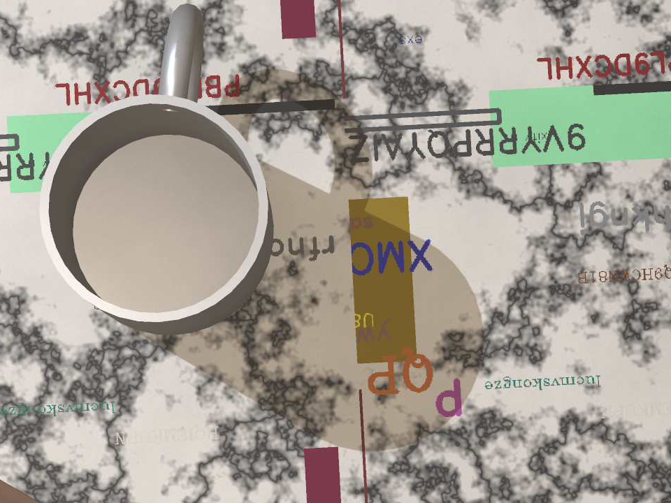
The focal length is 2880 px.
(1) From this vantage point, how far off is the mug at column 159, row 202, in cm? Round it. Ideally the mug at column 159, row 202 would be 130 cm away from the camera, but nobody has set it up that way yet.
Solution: About 102 cm.
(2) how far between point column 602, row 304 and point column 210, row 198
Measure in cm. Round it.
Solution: Looks like 14 cm.
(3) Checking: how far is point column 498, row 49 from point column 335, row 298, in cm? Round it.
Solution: Roughly 11 cm.
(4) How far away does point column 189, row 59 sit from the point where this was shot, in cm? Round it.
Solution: Roughly 95 cm.
